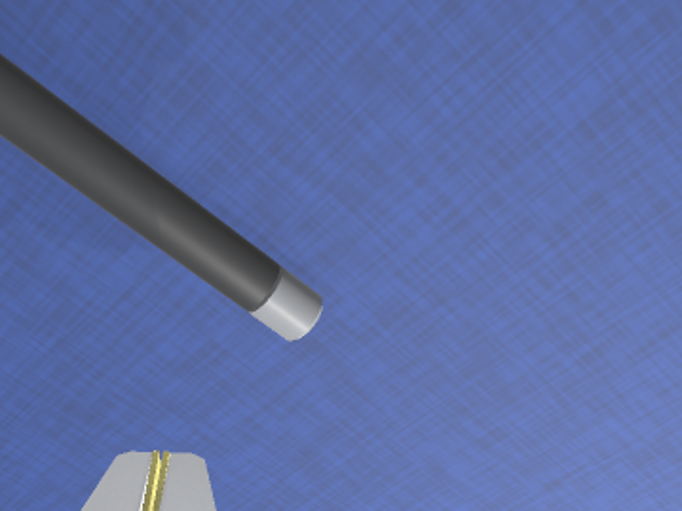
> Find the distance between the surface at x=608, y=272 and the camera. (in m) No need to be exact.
approx. 0.18 m
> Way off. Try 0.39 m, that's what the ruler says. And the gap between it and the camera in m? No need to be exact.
0.39 m
